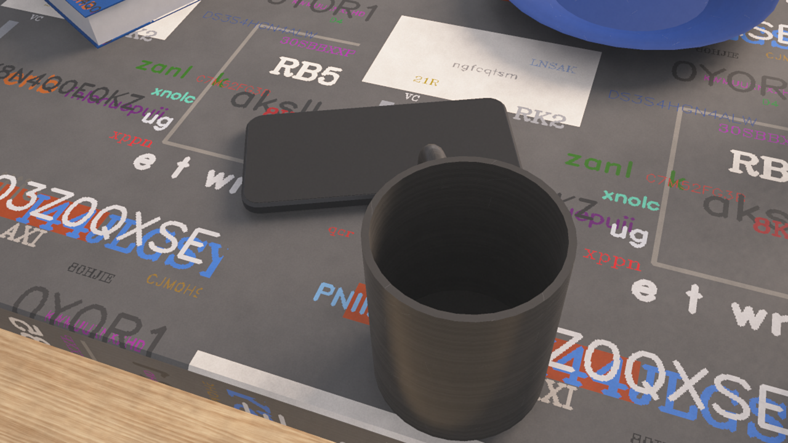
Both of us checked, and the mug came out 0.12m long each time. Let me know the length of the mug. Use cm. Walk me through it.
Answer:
True size ≈ 12.0 cm (given)
There's nothing to calculate: the length is 12.0 cm.
